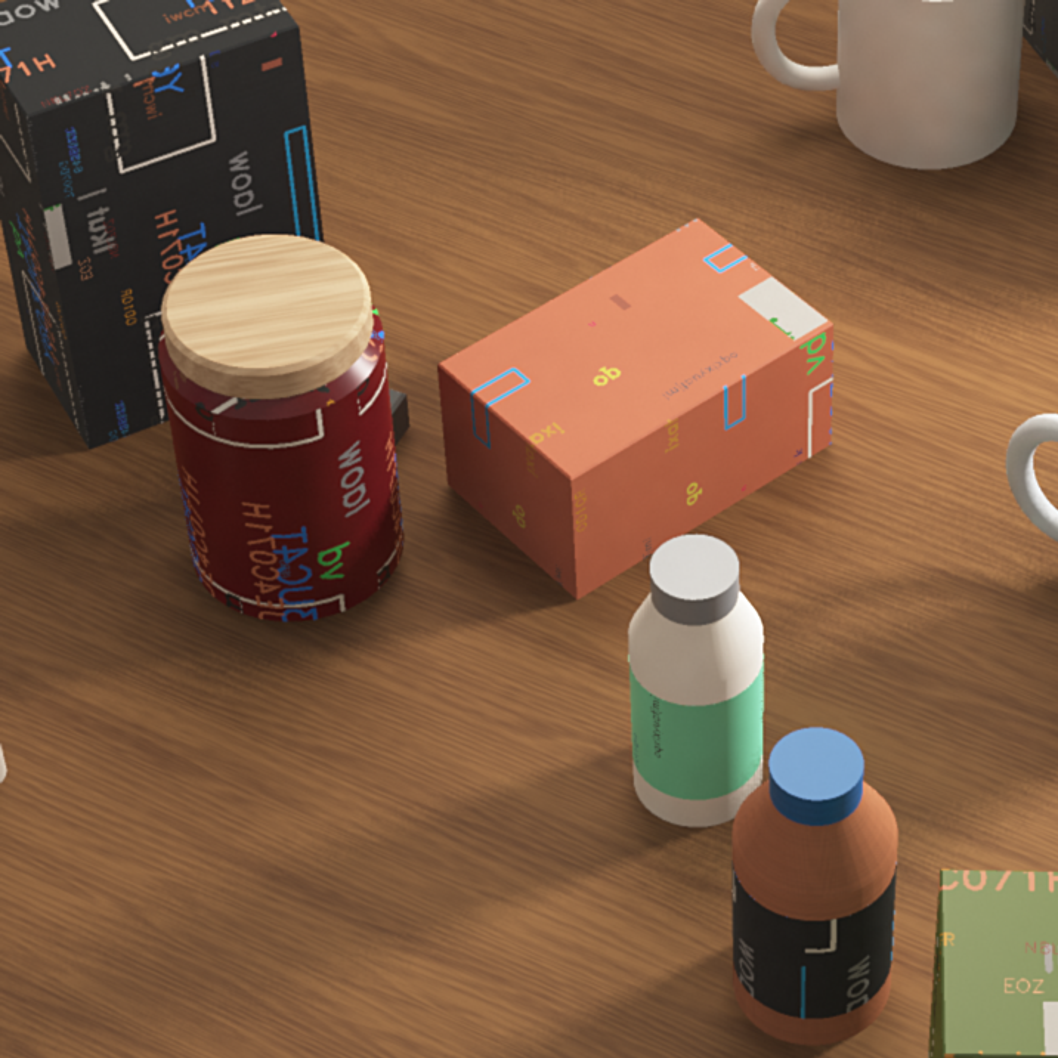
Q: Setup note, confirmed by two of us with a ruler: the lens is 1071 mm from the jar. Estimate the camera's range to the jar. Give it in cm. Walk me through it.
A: Depth ≈ 107.1 cm, as given
There's nothing to calculate: the depth is 107.1 cm.
